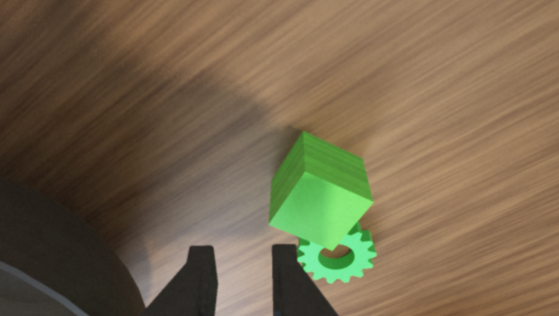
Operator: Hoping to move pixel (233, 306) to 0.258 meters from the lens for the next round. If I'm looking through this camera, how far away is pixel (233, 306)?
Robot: About 0.226 meters.
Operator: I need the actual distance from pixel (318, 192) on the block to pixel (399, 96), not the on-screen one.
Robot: About 0.046 meters.
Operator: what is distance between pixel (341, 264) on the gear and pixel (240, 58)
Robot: About 0.106 meters.
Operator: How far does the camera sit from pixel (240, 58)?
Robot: About 0.151 meters.
